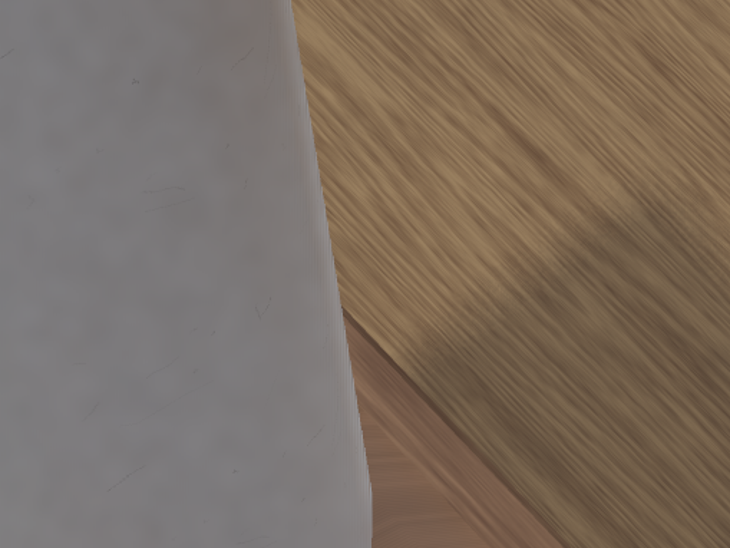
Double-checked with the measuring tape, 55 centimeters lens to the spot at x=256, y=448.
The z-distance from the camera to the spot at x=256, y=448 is 55 centimeters.
